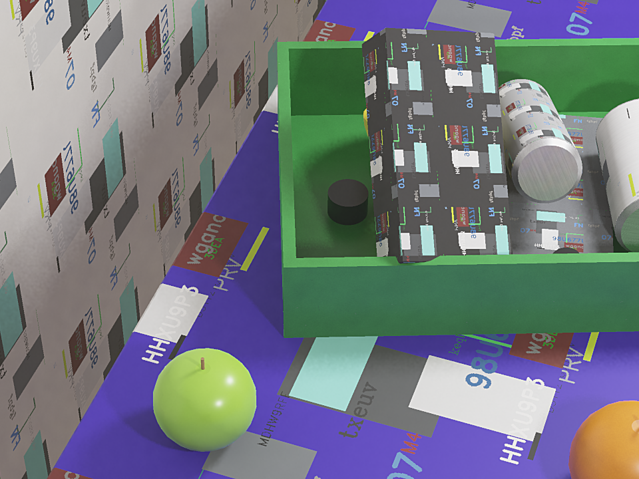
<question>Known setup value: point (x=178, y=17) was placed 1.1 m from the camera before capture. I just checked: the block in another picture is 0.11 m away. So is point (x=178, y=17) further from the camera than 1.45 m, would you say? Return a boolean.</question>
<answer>false</answer>
